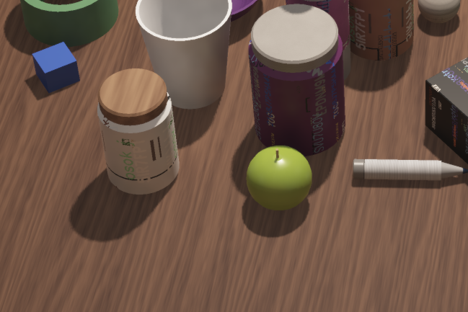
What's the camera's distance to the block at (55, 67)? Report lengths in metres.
about 1.81 m
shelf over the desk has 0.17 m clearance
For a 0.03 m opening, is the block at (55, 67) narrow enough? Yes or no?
no
